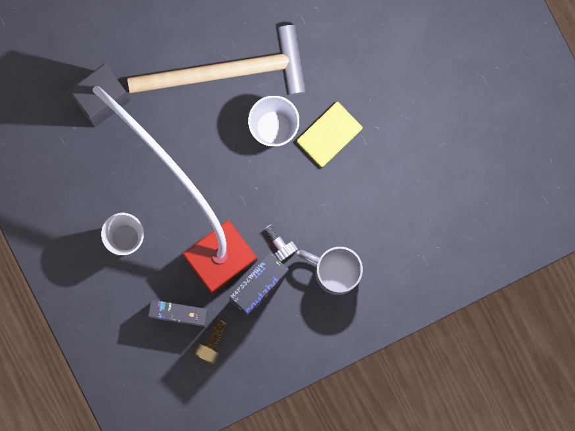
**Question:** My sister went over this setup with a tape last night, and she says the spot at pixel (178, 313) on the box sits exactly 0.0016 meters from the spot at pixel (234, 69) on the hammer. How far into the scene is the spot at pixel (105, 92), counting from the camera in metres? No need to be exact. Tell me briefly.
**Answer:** Around 4.5 meters.

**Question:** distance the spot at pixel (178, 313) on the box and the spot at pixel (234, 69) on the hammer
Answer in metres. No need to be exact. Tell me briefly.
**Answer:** About 0.4 meters, going by the photo. Is 0.0016 meters a typo?

